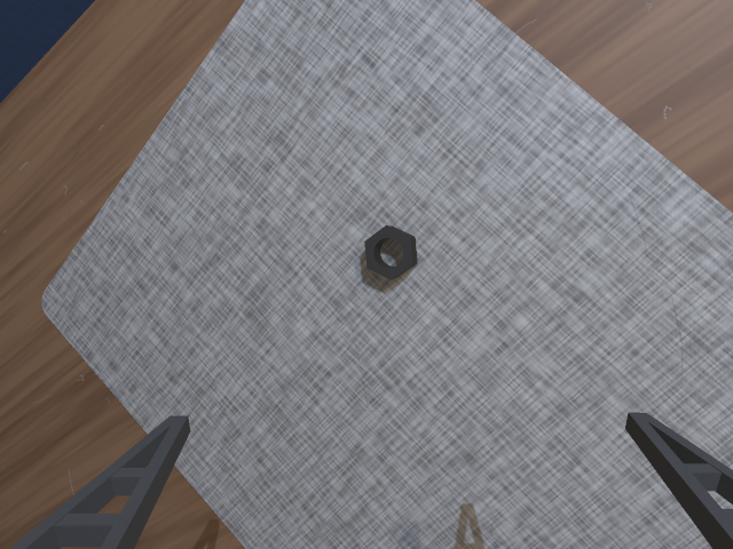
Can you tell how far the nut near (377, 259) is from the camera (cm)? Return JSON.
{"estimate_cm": 21.4}

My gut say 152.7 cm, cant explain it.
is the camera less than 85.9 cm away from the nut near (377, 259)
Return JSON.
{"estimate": true}

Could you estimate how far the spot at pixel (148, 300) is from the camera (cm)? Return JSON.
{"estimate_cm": 25.8}

